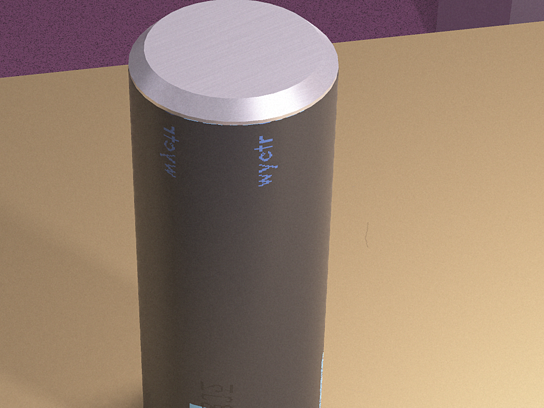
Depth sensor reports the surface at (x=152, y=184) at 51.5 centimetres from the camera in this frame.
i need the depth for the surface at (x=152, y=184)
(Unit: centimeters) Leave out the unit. 51.5
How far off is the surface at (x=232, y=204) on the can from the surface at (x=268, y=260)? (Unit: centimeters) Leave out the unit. 2.7
